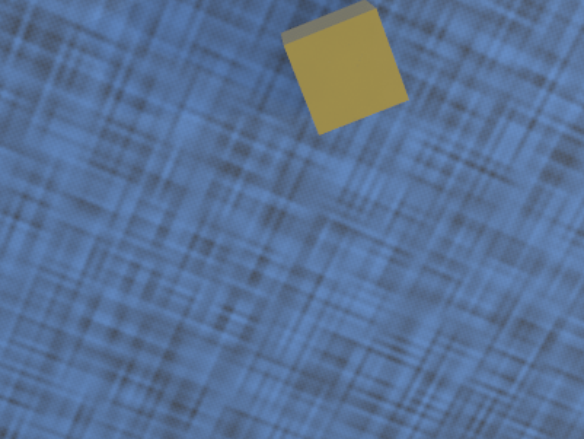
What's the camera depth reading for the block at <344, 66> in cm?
~38 cm
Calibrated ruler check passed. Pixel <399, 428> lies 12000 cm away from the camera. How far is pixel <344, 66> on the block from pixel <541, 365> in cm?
~18.2 cm
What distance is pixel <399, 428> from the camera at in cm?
About 47.1 cm, going by the photo. Is 12000 cm a typo?
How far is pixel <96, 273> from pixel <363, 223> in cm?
~12.1 cm
